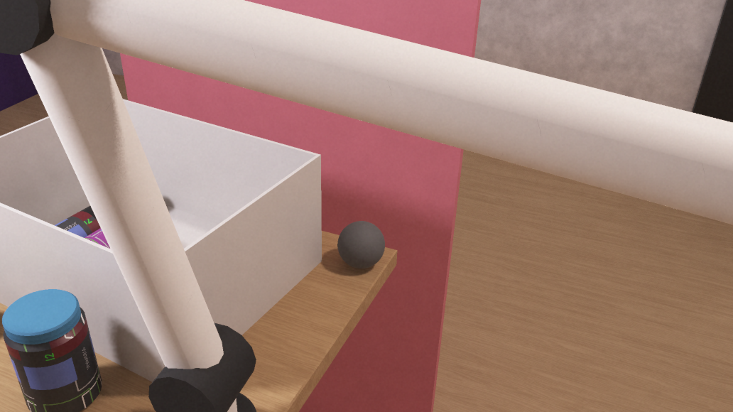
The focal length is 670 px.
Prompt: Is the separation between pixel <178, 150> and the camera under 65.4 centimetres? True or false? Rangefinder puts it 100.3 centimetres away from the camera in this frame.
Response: false

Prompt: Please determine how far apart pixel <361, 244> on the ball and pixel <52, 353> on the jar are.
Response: 40.9 centimetres

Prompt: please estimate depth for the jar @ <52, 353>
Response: 65.2 centimetres

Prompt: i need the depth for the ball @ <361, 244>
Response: 90.9 centimetres

